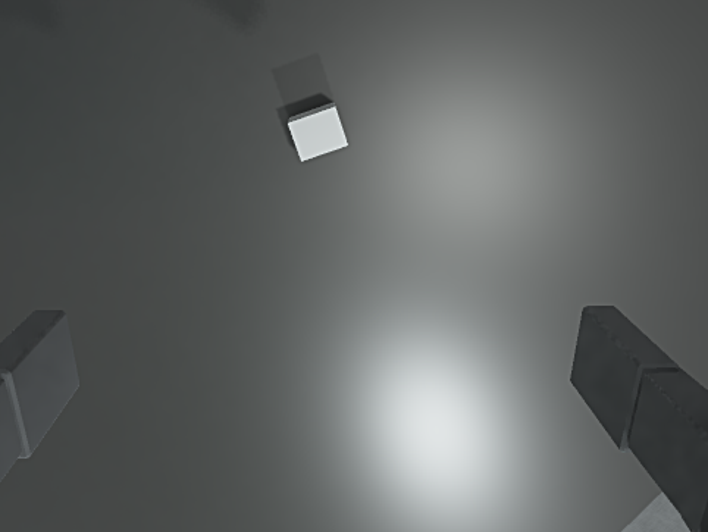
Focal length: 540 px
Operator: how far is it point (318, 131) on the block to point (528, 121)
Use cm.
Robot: 15.1
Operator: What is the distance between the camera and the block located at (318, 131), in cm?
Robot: 35.2
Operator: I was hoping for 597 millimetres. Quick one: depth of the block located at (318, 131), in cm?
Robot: 35.2
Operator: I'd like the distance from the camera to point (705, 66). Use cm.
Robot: 38
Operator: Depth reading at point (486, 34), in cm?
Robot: 36.1
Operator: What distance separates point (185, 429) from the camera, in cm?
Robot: 47
